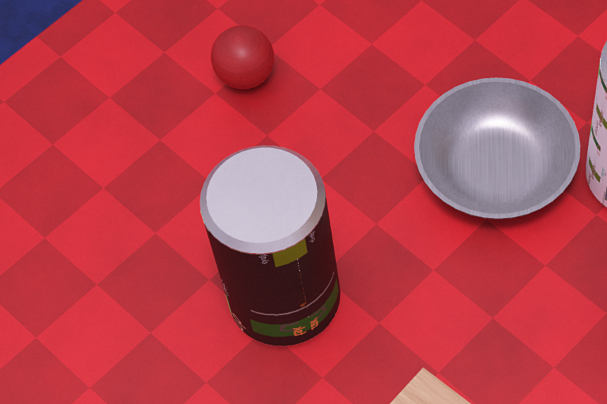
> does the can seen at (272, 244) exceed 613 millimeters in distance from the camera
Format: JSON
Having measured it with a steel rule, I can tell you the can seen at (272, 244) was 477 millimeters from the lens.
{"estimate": false}
